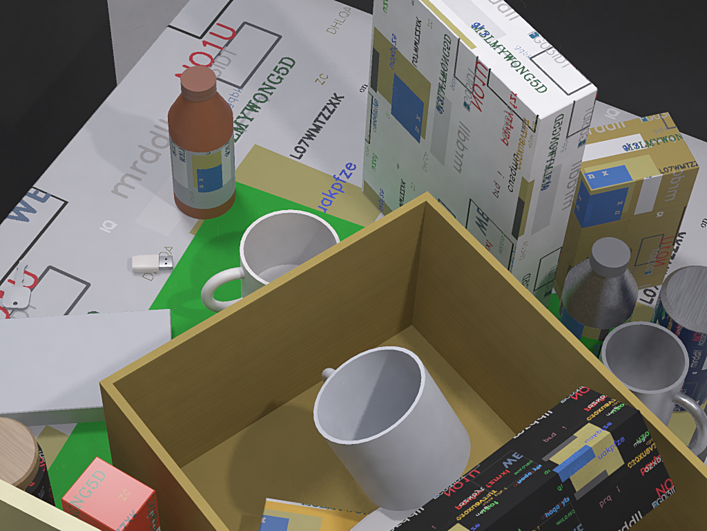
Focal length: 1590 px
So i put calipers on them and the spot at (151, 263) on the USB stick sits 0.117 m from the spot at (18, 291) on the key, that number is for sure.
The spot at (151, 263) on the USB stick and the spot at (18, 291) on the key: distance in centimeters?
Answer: 11.7 centimeters
